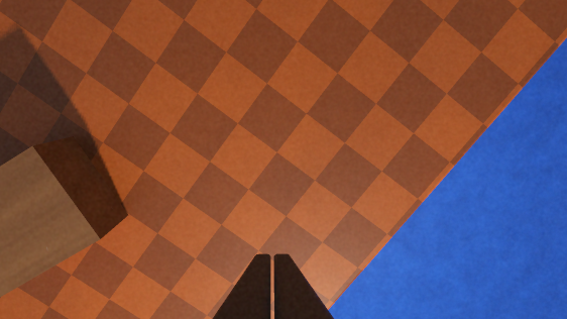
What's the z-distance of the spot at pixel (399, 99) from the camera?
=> 176 millimeters
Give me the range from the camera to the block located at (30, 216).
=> 153 millimeters
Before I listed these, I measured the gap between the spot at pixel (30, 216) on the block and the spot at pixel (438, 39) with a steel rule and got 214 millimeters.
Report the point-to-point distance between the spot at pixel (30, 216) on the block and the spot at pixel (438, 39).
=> 214 millimeters
